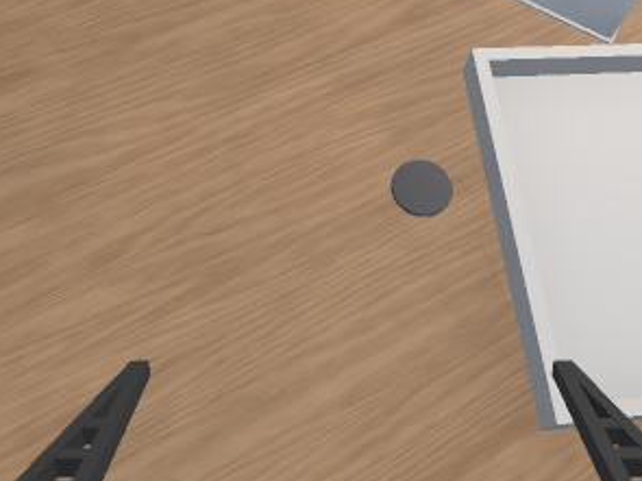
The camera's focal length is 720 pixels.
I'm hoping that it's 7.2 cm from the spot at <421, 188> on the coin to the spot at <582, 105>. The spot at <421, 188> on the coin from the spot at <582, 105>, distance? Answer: Around 8.4 cm.
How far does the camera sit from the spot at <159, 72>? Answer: Around 29.7 cm.
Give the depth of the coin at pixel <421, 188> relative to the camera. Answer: Around 28.4 cm.
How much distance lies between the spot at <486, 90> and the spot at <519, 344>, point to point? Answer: Around 10.3 cm.
